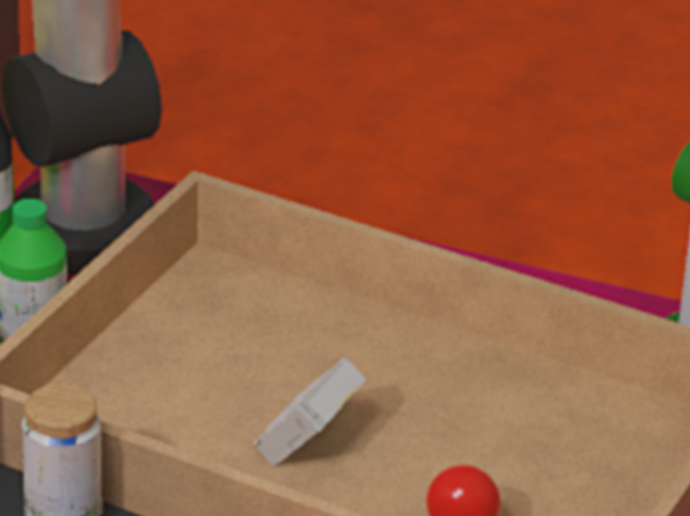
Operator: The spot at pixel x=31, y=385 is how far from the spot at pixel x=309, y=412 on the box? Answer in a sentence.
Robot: Taking depth into account, the spot at pixel x=309, y=412 on the box and the spot at pixel x=31, y=385 are 27 cm apart.
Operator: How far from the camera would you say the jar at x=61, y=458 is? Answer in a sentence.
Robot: The z-distance from the camera to the jar at x=61, y=458 is 231 cm.
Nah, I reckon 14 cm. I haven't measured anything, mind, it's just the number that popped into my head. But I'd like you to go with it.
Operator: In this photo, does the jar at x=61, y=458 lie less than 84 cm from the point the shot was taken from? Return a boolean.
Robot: false
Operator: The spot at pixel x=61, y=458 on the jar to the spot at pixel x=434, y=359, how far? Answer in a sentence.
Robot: The spot at pixel x=61, y=458 on the jar and the spot at pixel x=434, y=359 are 43 cm apart.
